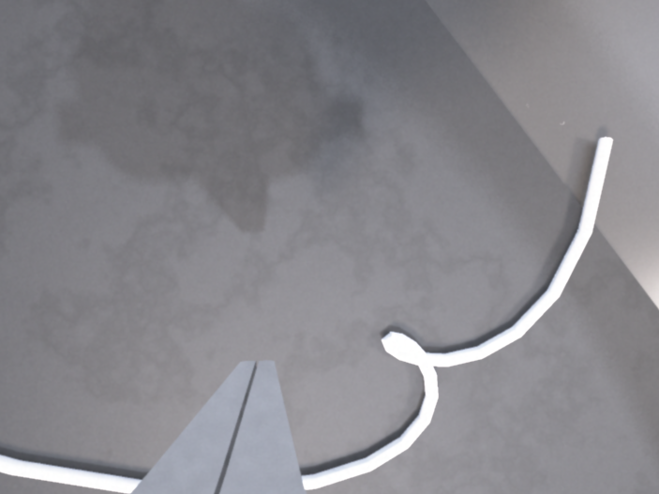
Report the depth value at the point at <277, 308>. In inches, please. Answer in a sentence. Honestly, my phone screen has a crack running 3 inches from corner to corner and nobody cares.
In camera coordinates, the point at <277, 308> has a depth of 7.4 inches.
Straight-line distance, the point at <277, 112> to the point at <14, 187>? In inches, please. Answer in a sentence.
The segment joining the point at <277, 112> and the point at <14, 187> has a length of 5 inches.
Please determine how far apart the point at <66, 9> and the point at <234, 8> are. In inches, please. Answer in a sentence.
The direct distance between the point at <66, 9> and the point at <234, 8> works out to 3.1 inches.
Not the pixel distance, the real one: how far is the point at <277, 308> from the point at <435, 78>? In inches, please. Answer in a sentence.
As the crow flies, the point at <277, 308> to the point at <435, 78> is 5.5 inches.
